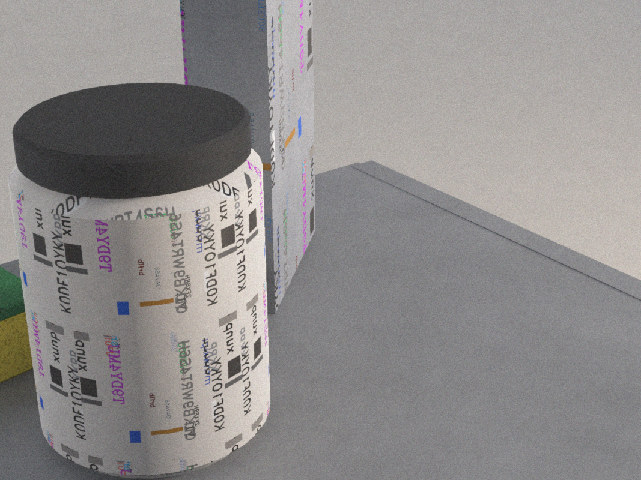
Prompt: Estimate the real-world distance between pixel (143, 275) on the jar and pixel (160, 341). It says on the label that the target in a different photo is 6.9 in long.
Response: 1 in

